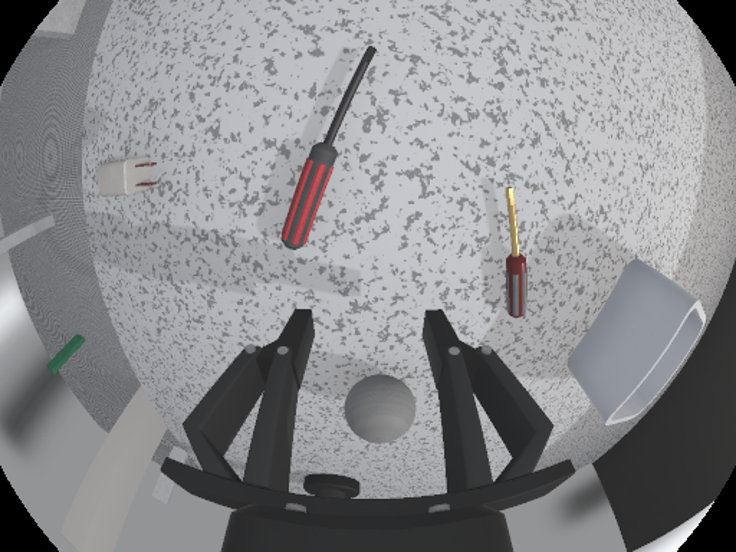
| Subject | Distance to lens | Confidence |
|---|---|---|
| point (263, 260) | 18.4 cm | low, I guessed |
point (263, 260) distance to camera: 15.1 cm.
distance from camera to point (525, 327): 17.5 cm.
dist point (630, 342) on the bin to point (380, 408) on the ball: 21.3 cm.
